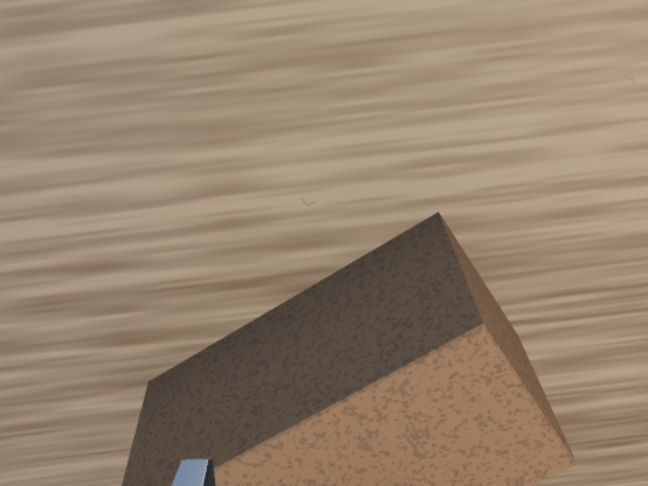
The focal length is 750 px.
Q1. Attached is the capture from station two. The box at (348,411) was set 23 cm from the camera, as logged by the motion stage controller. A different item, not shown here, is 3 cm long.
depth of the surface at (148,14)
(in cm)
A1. The depth is 24.7 cm.

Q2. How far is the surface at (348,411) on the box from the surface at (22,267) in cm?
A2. It comes to 14.3 cm.

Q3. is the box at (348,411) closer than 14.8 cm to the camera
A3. no

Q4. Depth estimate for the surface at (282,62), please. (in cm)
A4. It's 25.6 cm away.

